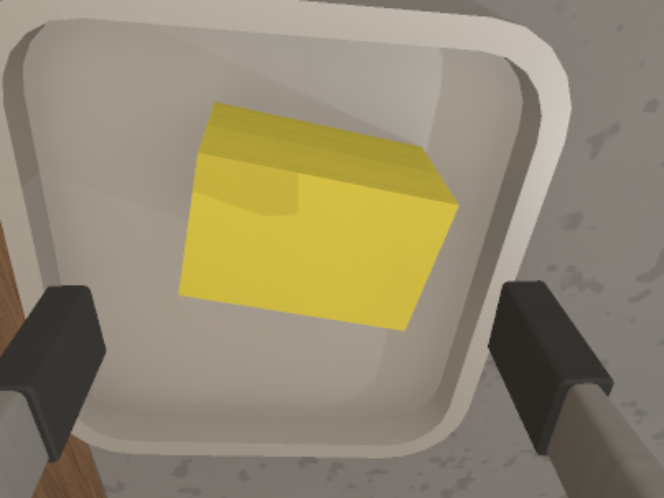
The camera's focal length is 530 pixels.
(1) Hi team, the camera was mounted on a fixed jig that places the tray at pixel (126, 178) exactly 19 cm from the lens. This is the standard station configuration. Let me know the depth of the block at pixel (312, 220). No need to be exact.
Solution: 15 cm.
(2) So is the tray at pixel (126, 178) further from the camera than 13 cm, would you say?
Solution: Yes.
